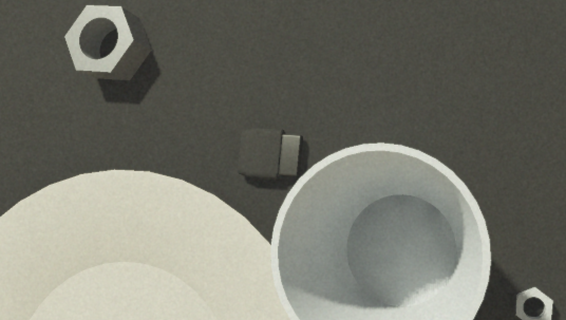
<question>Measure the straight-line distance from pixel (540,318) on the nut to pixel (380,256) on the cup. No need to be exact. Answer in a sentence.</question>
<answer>That's roughly 8cm.</answer>
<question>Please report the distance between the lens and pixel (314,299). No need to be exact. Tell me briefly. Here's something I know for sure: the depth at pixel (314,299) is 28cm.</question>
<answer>28cm.</answer>
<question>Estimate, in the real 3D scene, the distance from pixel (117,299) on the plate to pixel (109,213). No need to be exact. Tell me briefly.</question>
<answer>Straight line: 5cm.</answer>
